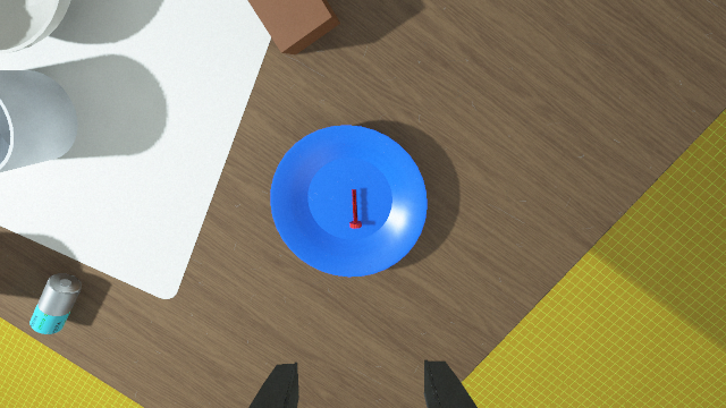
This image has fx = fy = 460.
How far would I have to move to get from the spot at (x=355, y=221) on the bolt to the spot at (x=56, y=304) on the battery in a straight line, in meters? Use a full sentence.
Going straight from the spot at (x=355, y=221) on the bolt to the spot at (x=56, y=304) on the battery covers 0.338 meters.
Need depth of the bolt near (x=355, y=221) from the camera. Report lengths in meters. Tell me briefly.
The bolt near (x=355, y=221) is at a depth of 0.456 meters.
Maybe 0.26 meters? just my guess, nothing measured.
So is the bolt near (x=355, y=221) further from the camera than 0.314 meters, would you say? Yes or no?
Yes
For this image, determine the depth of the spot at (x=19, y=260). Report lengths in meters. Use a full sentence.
The camera is separated from the spot at (x=19, y=260) by 0.519 meters.
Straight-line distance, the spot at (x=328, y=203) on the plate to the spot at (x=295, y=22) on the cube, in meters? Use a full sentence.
The distance from the spot at (x=328, y=203) on the plate to the spot at (x=295, y=22) on the cube is 0.174 meters.
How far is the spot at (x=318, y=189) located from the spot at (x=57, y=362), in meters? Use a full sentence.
The direct distance between the spot at (x=318, y=189) and the spot at (x=57, y=362) works out to 1.777 meters.
